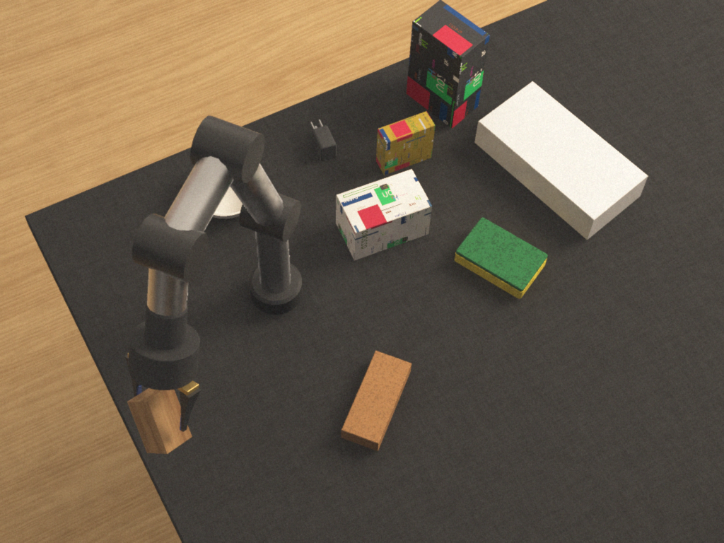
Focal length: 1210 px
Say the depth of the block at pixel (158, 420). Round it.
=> Roughly 1.3 metres.
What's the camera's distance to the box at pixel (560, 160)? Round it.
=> Roughly 1.7 metres.
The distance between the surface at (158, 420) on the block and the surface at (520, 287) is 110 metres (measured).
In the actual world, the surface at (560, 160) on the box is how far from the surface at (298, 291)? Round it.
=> Roughly 0.4 metres.
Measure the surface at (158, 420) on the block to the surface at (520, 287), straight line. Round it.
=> About 0.5 metres, going by the photo. Is 110 metres a typo?
